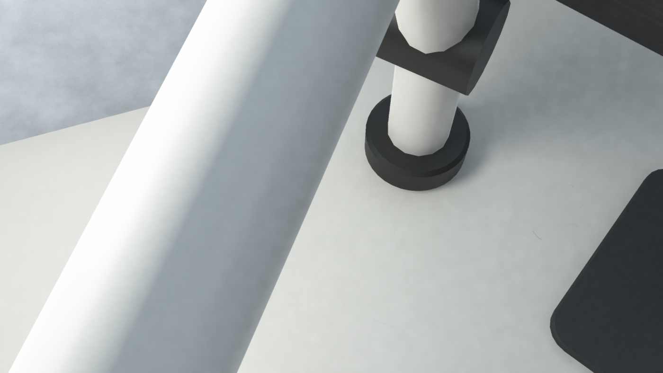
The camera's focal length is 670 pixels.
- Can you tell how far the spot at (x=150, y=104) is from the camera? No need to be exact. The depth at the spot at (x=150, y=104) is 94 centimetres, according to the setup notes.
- 94 centimetres.
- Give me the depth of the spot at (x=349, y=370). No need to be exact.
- 77 centimetres.
